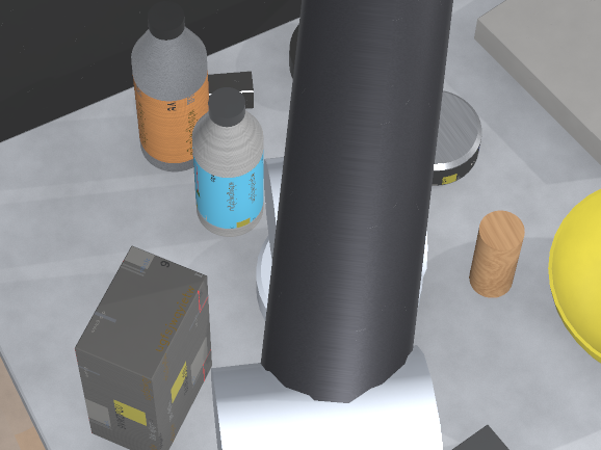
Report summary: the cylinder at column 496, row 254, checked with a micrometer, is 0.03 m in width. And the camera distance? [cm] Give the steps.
Real size ≈ 3.0 cm (from the question)
Endpoints: (475, 249), (518, 259)
Size in the image = sqrt((518 - 475)^2 + (259 - 249)^2) = 44 px
Focal length ≈ 1850 px
Distance from the camera = focal length * real size / size in the image = 1850 * 3.0 / 44 = 126.1 cm
